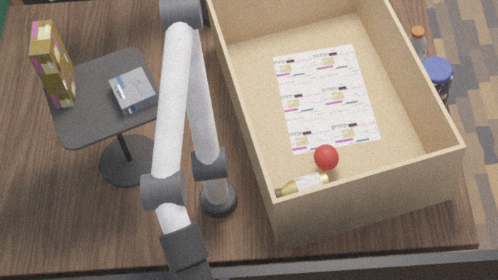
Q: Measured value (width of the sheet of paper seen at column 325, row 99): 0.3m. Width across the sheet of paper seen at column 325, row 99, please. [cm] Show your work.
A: Real size ~ 30.0 cm (your figure)
Answer: 30.0 cm
